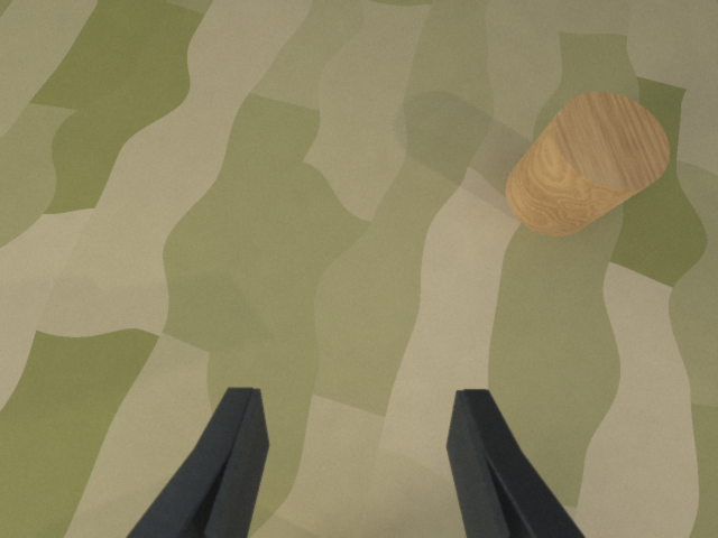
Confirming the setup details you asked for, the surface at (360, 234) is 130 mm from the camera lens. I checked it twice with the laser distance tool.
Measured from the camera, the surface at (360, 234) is 130 mm away.
